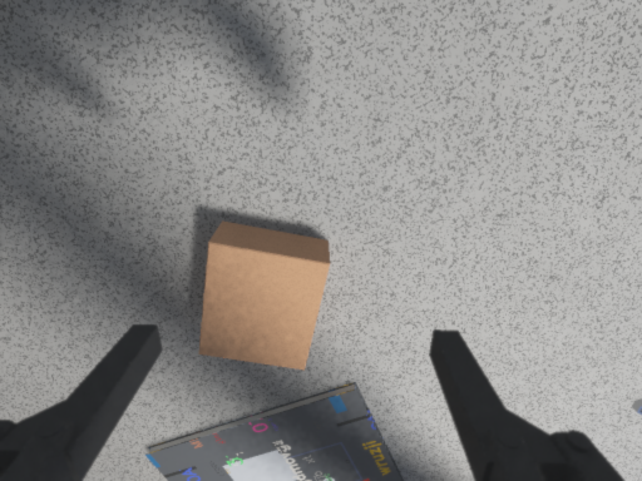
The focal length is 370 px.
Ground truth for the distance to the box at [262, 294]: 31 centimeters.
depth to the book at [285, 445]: 44 centimeters
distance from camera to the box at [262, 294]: 31 centimeters
